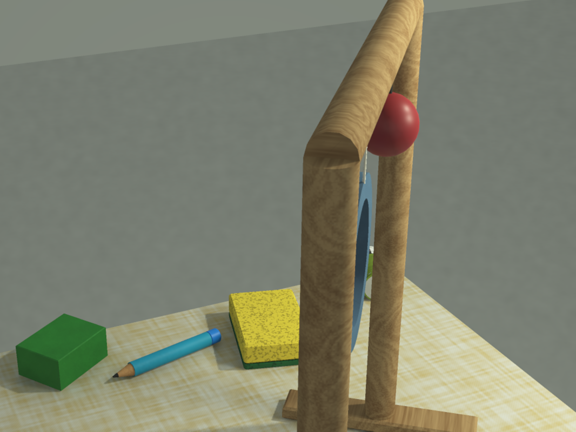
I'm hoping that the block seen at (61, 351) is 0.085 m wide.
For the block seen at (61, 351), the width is 0.058 m.
